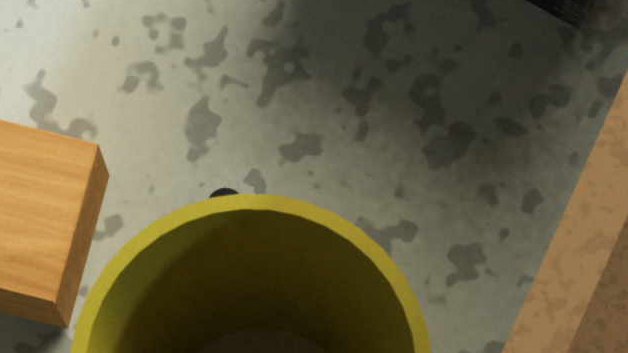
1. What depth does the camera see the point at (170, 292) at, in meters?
0.688 m.
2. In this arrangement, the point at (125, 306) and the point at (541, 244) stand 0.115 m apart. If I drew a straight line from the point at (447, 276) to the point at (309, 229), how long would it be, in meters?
0.089 m.
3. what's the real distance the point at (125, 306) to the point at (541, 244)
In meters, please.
0.115 m.
